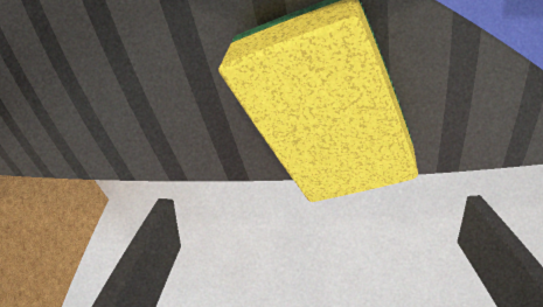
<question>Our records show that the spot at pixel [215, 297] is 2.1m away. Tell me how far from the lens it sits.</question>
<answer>2.1m</answer>
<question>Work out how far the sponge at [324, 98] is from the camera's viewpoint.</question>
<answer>0.128m</answer>
